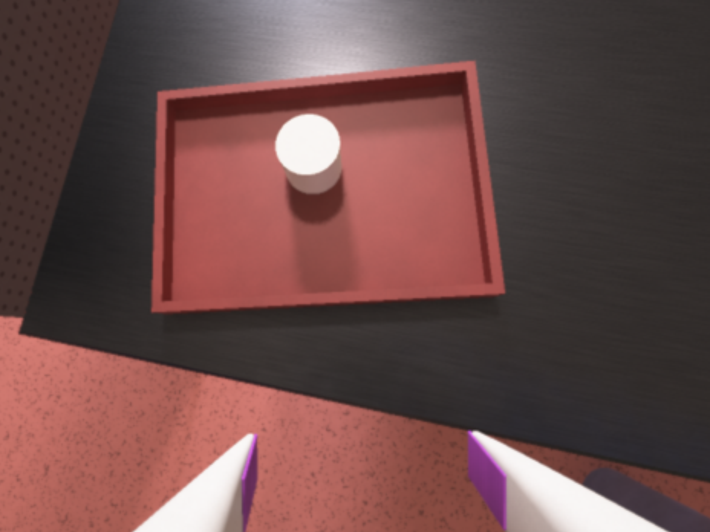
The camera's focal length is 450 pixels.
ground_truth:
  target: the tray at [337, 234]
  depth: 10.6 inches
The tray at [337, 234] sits 10.6 inches from the camera.
